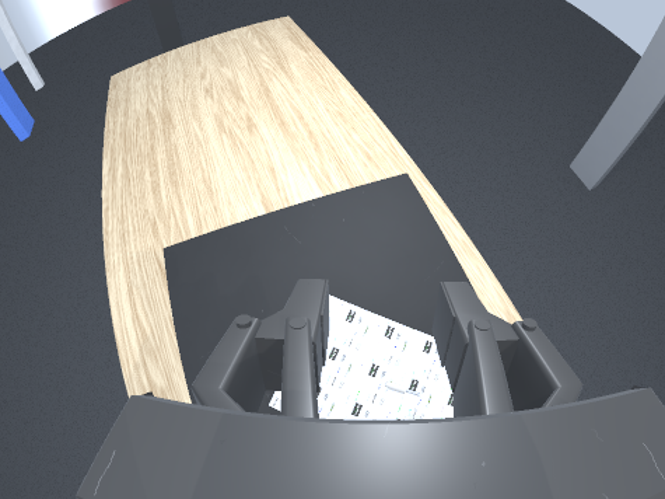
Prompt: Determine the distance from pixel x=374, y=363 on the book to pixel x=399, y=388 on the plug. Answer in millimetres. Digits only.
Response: 43

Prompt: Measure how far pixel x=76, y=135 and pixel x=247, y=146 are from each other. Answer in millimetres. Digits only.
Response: 1851

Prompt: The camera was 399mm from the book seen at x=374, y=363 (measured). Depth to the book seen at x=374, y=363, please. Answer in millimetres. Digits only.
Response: 399

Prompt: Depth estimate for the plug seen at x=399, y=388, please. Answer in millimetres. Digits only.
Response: 375

